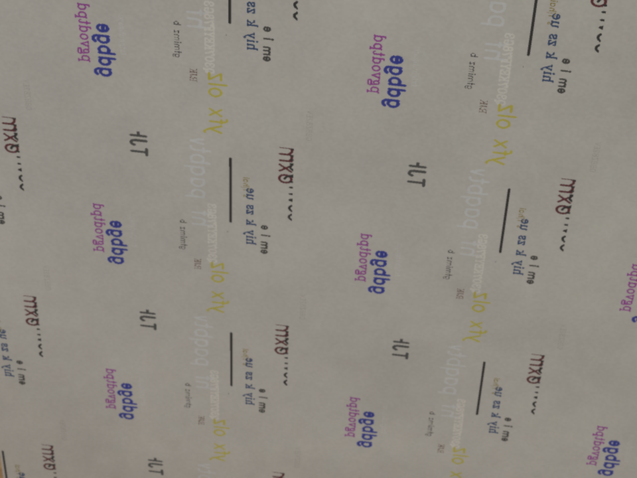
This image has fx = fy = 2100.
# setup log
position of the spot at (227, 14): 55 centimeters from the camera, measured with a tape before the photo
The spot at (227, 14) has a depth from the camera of 55 centimeters.
